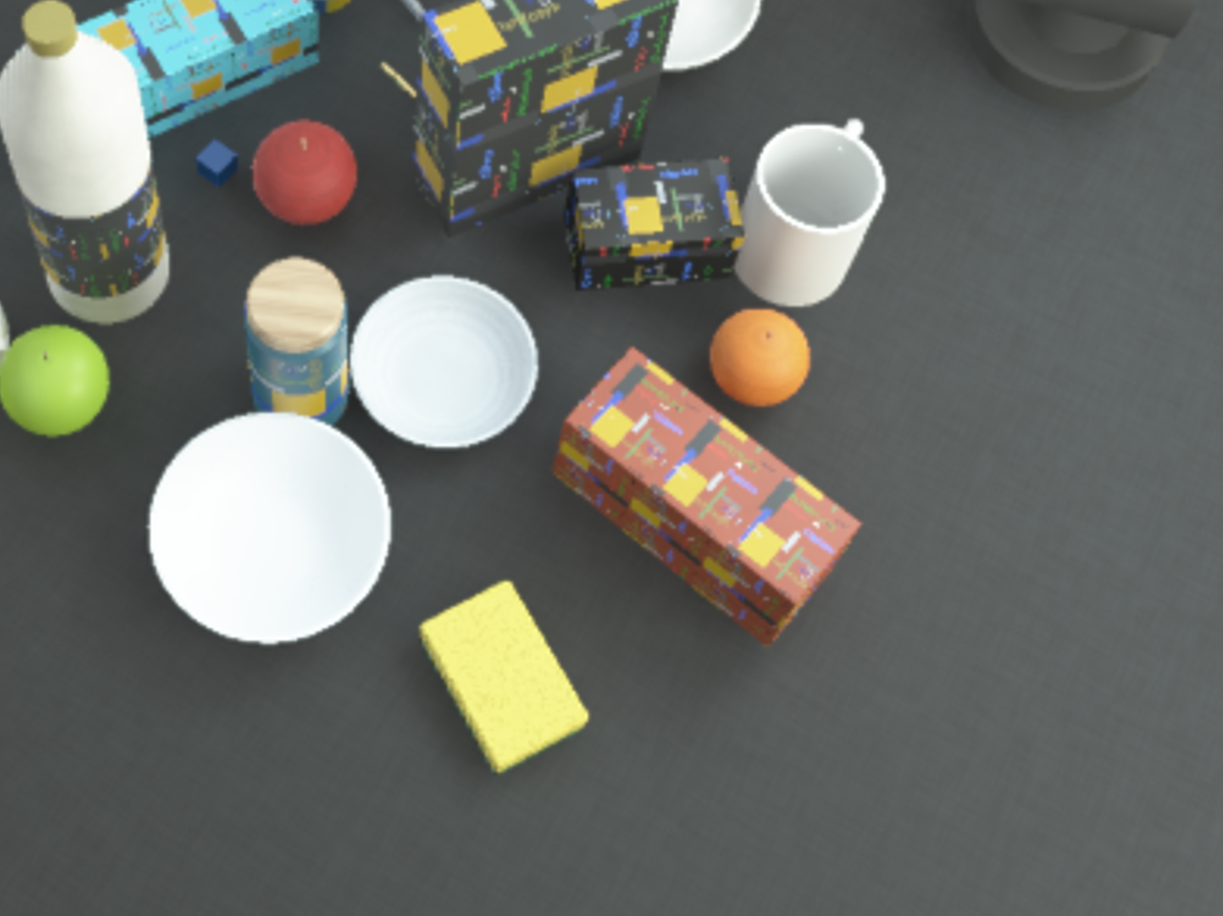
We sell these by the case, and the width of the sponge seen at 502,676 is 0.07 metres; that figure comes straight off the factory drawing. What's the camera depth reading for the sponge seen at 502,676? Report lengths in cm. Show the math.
True span = 7.0 cm (from the question)
Edge pixels: (455, 702), (548, 651)
Span in the image = sqrt((548 - 455)**2 + (702 - 651)**2) = 106 px
Focal length ~ 1940 px
Distance from the camera = focal length * true span / span in the image = 1940 * 7.0 / 106 = 128.1 cm
